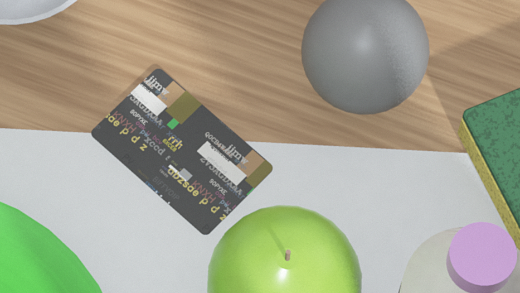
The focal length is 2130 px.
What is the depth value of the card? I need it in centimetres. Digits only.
113.6
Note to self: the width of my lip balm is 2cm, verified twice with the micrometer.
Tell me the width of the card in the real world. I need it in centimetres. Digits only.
5.3
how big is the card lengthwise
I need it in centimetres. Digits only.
8.6
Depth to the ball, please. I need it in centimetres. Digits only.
109
